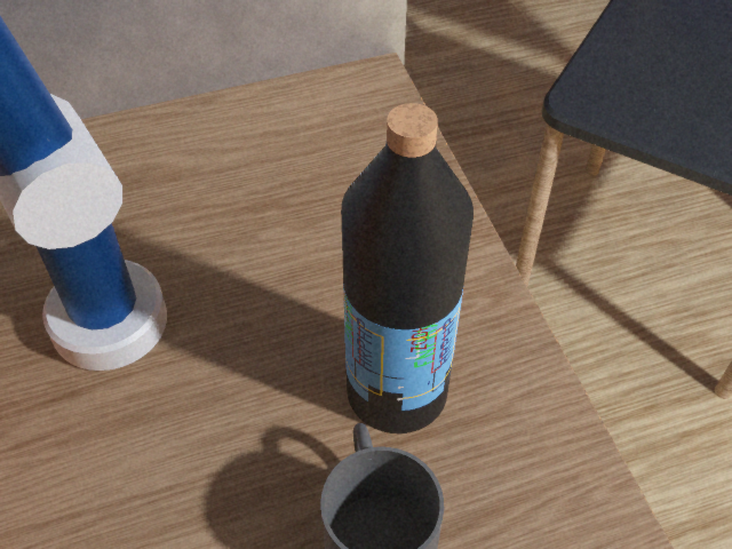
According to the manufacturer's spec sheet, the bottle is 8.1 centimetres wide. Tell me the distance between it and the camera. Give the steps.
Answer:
True span = 8.1 cm, as given
Opposite edges: (343, 268), (466, 268)
Span in pixels = 466 - 343 = 123 px
Focal length ~ 880 px
Depth = focal length * true span / span in pixels = 880 * 8.1 / 123 = 58.0 cm
